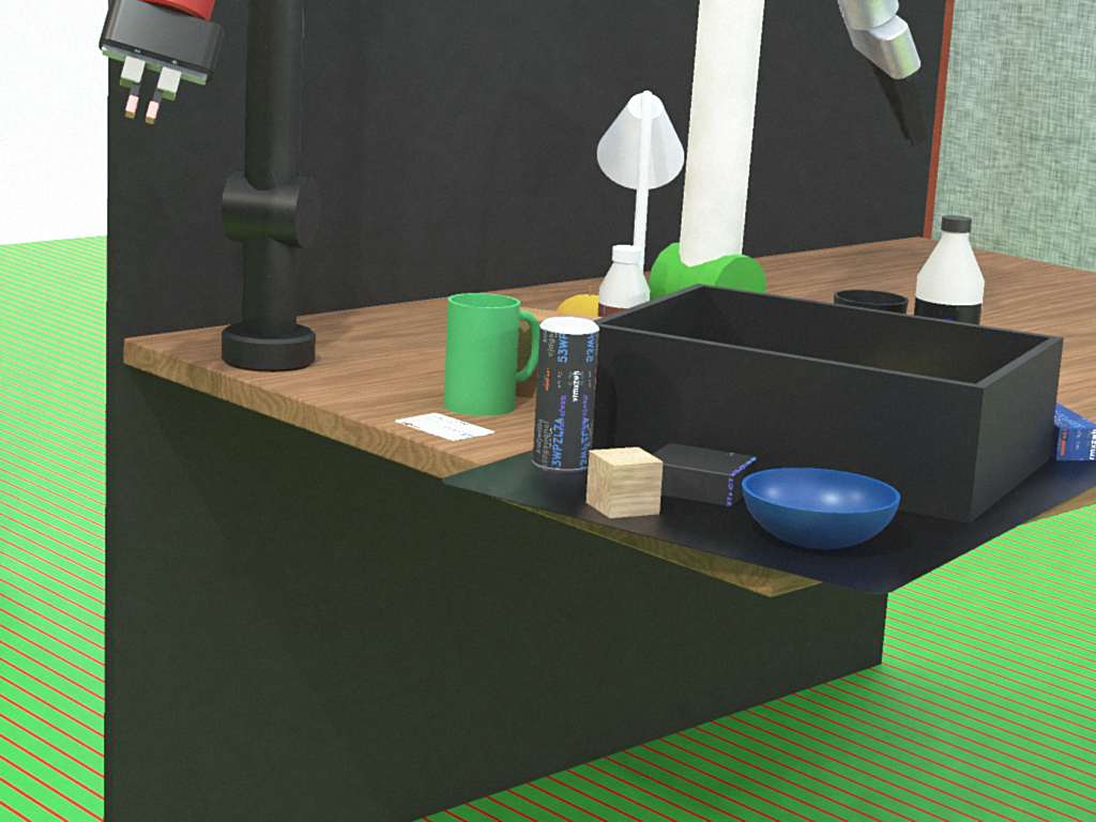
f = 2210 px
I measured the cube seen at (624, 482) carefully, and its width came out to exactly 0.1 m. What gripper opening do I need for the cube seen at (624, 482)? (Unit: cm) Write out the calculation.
Physical size = 10.0 cm (as stated)
No estimate is needed, so the answer is 10.0 cm.
